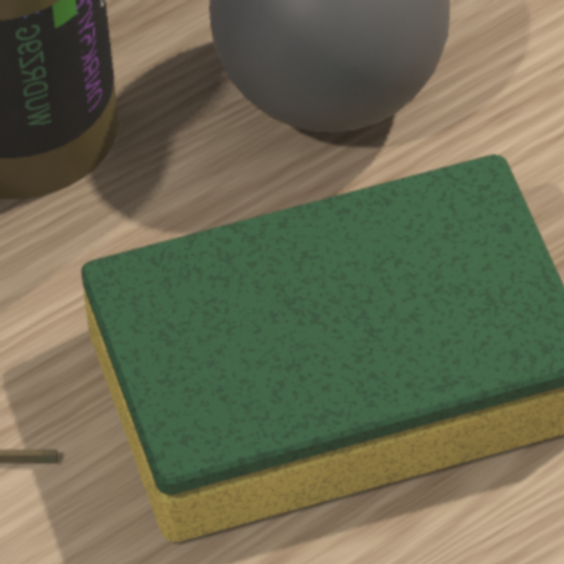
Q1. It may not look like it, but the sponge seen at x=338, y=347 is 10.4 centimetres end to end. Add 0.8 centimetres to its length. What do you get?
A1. 11.2 centimetres

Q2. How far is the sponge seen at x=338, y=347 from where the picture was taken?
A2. 92.6 centimetres

